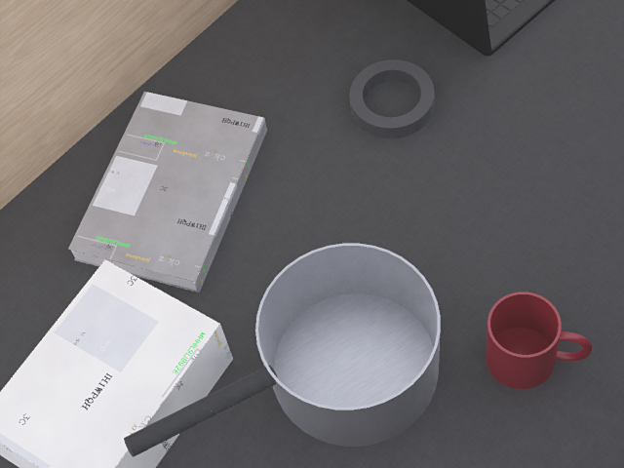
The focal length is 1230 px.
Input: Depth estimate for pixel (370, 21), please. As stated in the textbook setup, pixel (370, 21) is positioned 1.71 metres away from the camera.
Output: 1.71 metres
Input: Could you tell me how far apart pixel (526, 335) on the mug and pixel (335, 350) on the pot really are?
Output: 0.23 metres
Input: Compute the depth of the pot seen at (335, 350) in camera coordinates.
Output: 1.46 metres
